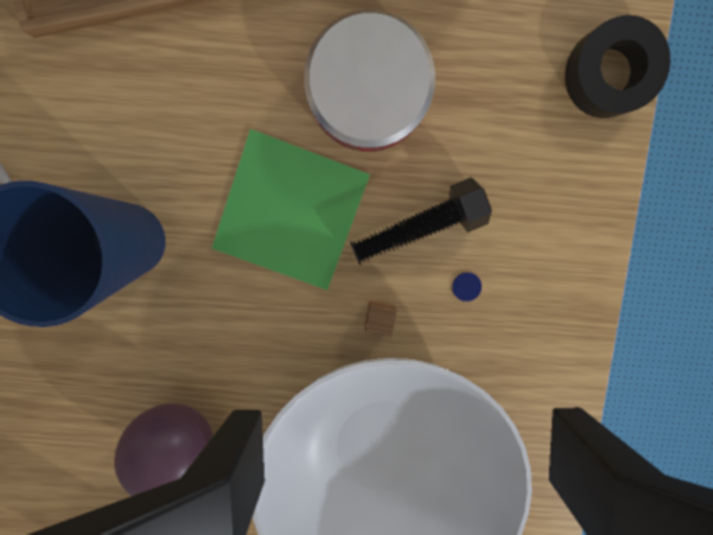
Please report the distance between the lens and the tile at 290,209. about 317 millimetres
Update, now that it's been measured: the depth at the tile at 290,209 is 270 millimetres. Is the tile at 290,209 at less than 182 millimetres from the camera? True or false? false
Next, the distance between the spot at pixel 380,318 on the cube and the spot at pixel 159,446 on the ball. about 146 millimetres
